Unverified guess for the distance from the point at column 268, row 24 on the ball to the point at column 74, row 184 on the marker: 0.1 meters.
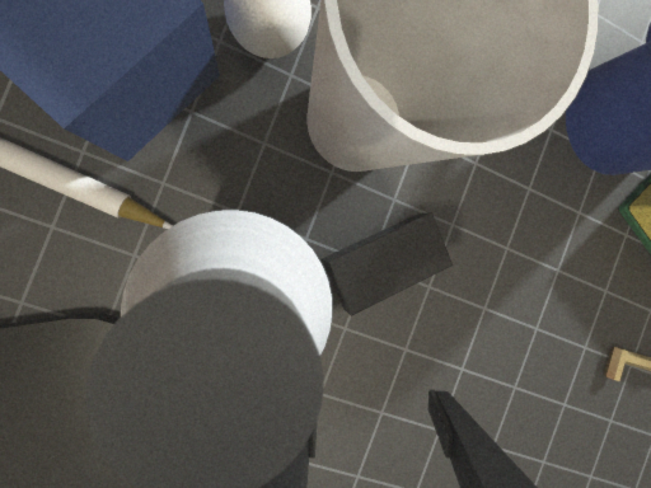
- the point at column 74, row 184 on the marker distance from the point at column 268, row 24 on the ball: 0.112 meters
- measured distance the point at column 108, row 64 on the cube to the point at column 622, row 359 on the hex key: 0.313 meters
